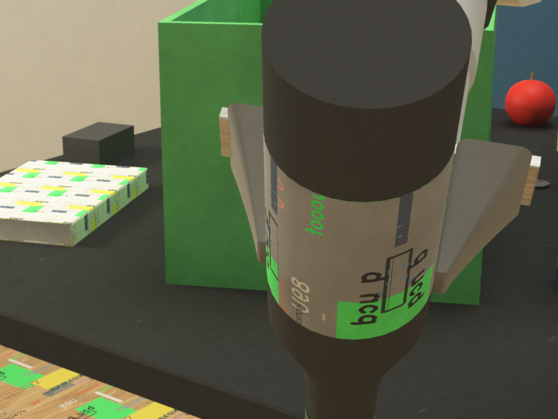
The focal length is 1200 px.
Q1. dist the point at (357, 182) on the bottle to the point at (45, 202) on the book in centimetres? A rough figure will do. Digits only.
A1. 85

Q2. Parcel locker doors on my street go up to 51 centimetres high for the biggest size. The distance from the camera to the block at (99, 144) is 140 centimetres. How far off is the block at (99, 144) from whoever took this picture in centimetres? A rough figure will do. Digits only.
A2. 140

